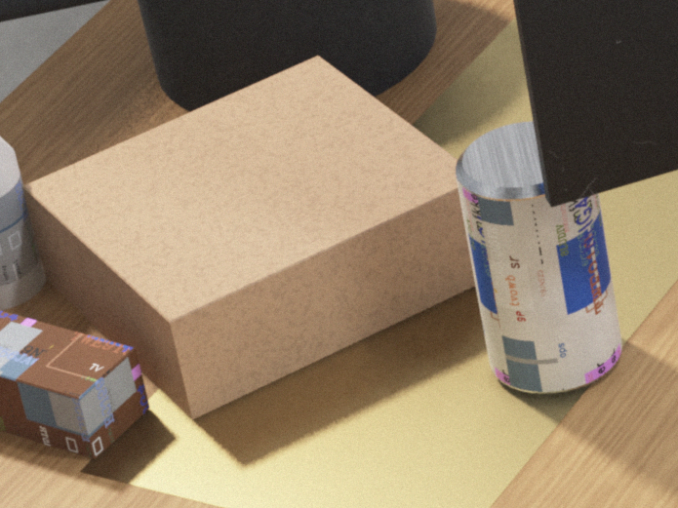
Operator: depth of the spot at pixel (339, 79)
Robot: About 1.95 m from the camera.
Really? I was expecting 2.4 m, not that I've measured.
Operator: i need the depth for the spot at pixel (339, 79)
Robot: 1.95 m from the camera.
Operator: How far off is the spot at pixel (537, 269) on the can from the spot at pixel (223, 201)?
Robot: It comes to 0.2 m.
